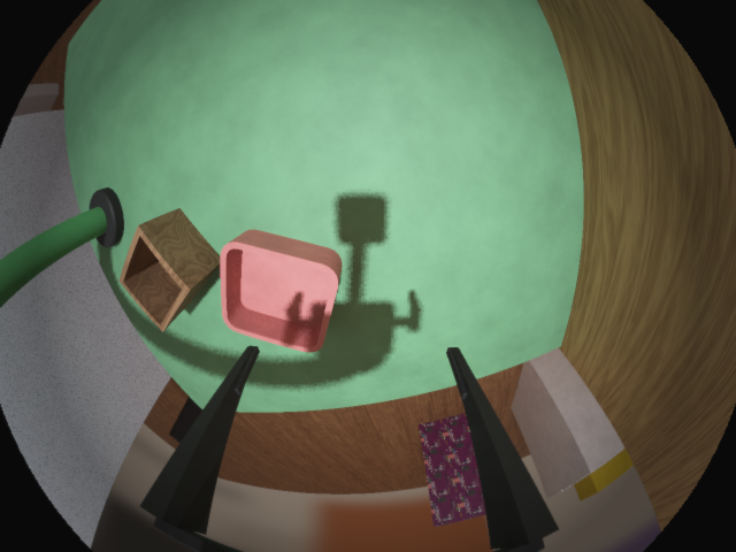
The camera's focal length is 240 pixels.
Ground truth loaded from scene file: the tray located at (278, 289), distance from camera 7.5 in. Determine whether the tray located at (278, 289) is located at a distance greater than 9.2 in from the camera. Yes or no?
no
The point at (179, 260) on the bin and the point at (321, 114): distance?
It comes to 5.6 in.
